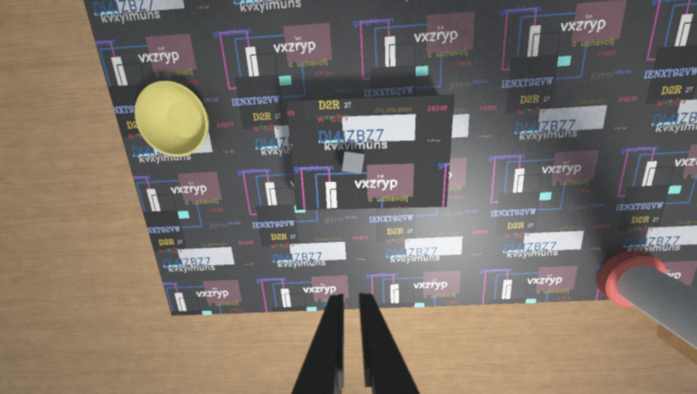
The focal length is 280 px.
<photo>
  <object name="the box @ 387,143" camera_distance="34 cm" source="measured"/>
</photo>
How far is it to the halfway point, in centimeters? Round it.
17 cm
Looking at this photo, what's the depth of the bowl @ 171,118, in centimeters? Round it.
~39 cm
